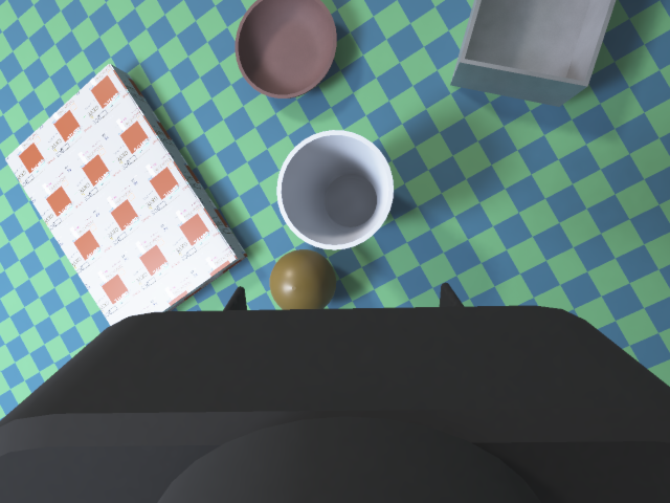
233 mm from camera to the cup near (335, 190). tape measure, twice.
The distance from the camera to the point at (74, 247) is 252 mm.
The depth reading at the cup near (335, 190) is 233 mm.
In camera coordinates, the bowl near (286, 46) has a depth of 232 mm.
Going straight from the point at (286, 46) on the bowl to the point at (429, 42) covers 93 mm.
